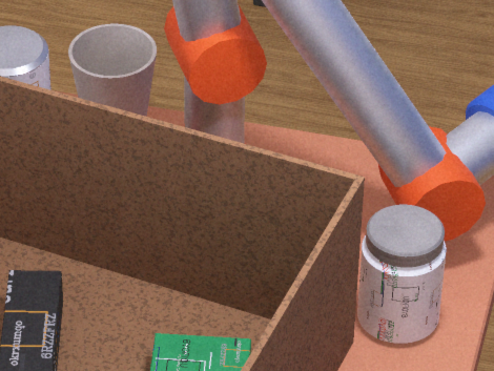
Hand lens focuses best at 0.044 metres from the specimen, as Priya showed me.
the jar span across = 0.06 metres
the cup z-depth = 1.96 metres
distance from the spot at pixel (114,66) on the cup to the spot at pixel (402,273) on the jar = 0.38 metres
